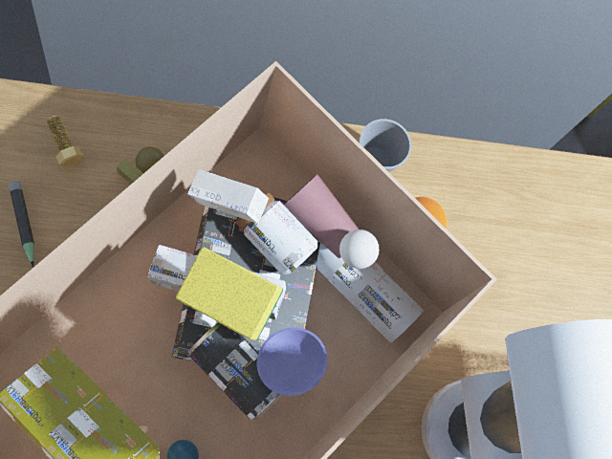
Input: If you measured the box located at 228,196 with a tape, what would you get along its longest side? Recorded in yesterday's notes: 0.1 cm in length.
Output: It looks closer to 0.1 metres, so I'd double-check that 0.1 cm.
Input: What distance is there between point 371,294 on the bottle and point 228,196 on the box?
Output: 0.27 metres
